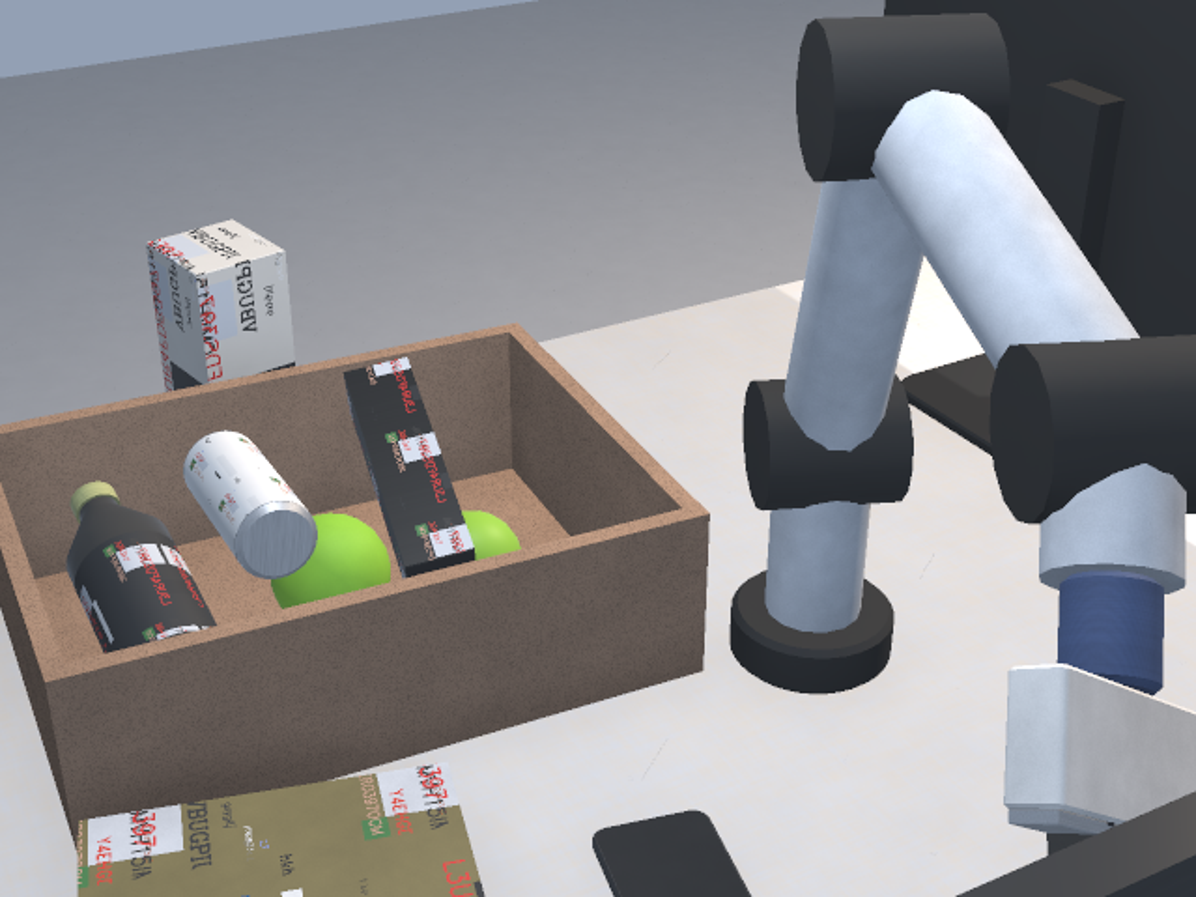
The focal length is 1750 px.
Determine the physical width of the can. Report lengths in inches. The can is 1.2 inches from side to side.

1.2 inches

